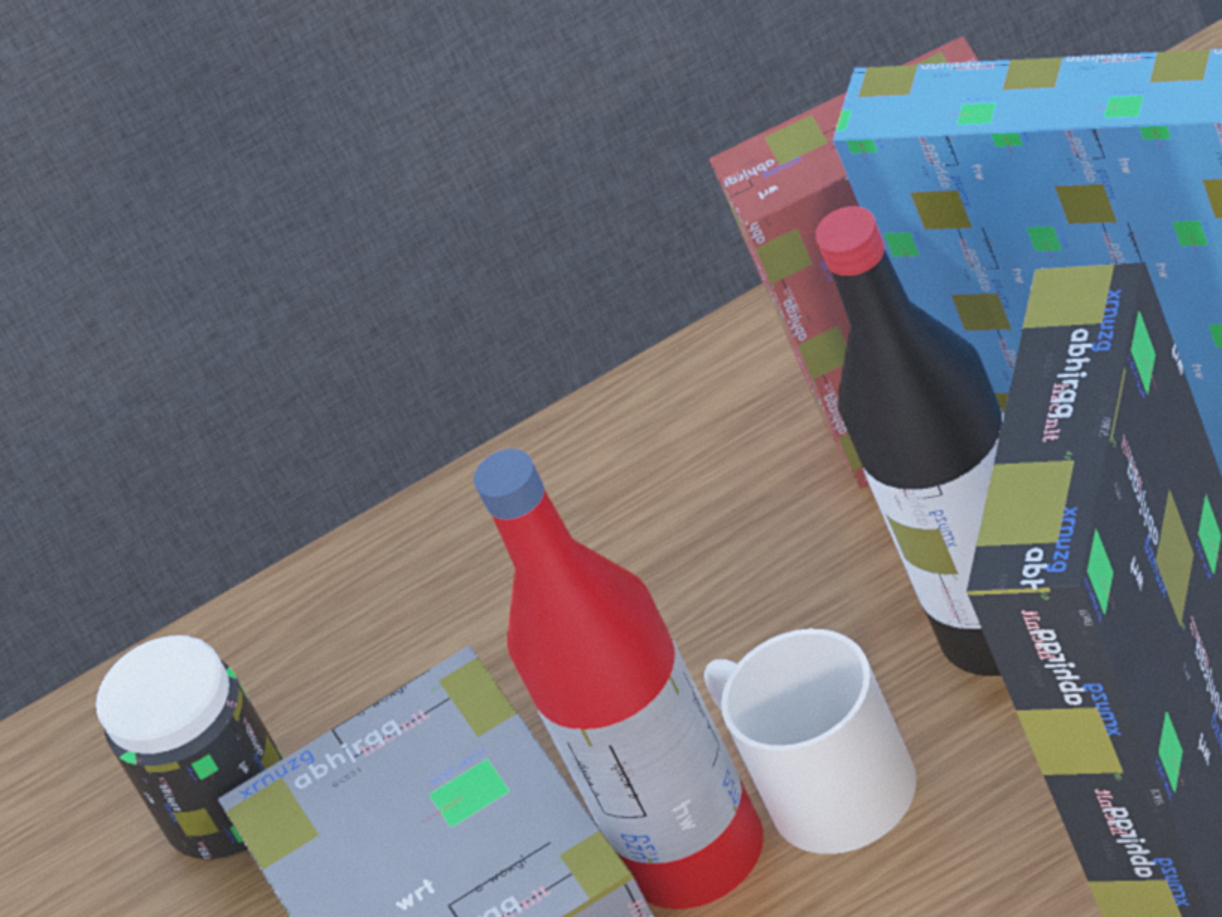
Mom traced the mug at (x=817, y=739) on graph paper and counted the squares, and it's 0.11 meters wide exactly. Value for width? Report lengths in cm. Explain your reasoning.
Real size = 11.0 cm (as stated)
No estimate is needed, so the answer is 11.0 cm.
